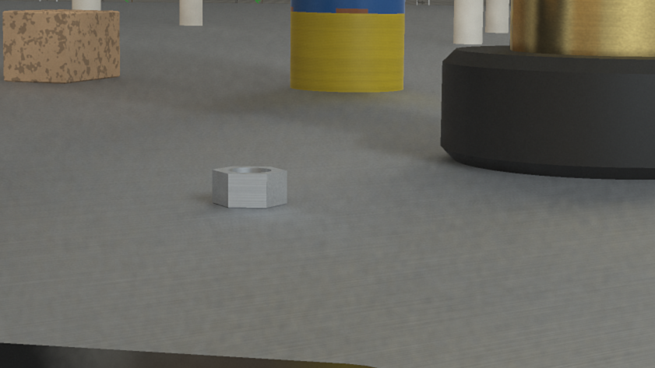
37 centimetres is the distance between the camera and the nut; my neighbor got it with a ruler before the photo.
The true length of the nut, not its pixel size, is 2 centimetres.
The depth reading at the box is 79 centimetres.
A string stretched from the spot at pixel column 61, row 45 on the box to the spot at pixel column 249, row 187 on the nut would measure 45 centimetres.
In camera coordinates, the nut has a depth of 37 centimetres.
